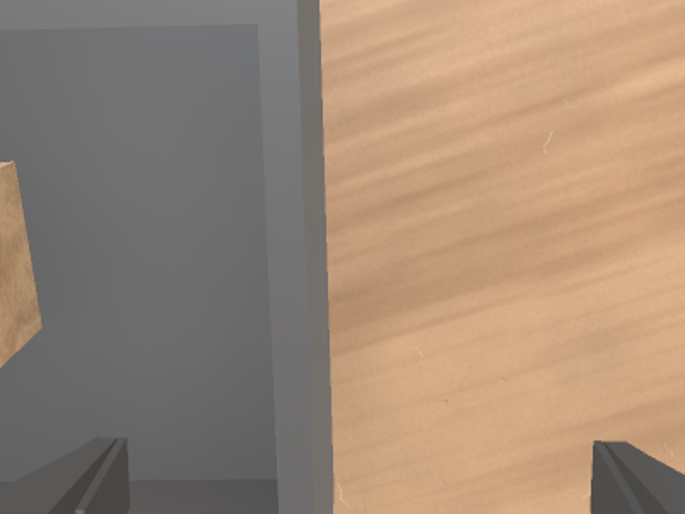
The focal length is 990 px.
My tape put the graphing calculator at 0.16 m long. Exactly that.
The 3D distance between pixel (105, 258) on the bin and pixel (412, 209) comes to 0.073 m.
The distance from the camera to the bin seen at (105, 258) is 0.233 m.
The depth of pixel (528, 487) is 0.247 m.
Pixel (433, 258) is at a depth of 0.234 m.
